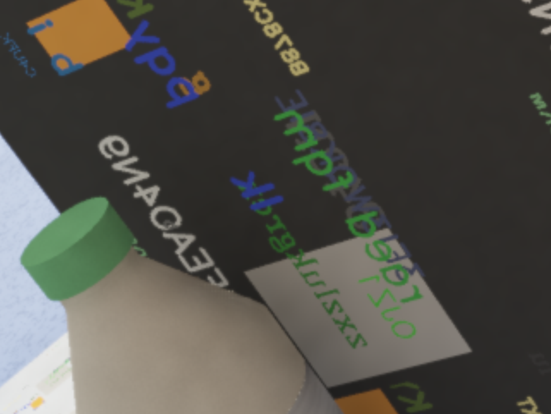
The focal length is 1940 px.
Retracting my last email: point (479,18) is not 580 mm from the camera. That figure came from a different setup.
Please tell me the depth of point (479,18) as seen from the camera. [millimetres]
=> It's 501 mm away.
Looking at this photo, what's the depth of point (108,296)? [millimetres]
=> About 542 mm from the camera.
